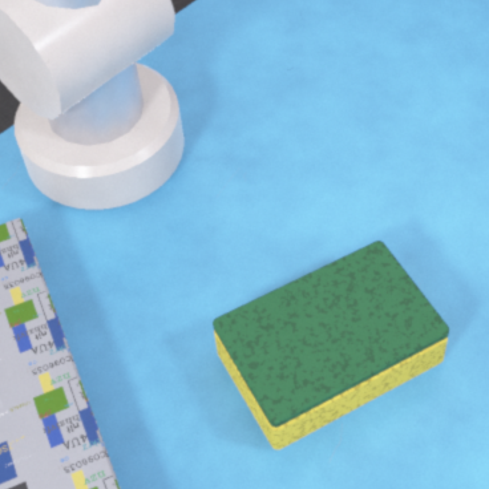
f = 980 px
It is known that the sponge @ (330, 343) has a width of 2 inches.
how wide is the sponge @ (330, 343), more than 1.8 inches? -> Yes.
